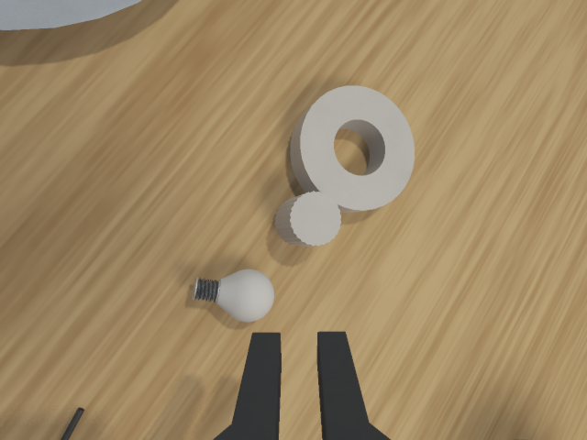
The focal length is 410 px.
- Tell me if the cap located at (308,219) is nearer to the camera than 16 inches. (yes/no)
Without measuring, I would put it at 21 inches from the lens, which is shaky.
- yes
